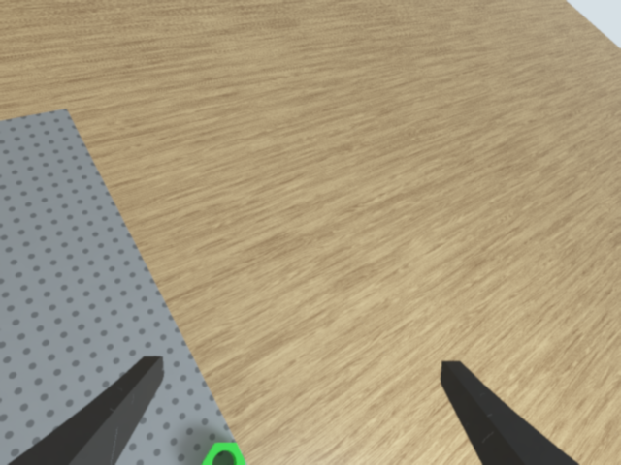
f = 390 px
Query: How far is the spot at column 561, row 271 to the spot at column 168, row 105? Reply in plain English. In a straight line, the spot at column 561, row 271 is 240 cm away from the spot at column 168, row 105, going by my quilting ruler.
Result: It comes to 240 cm.
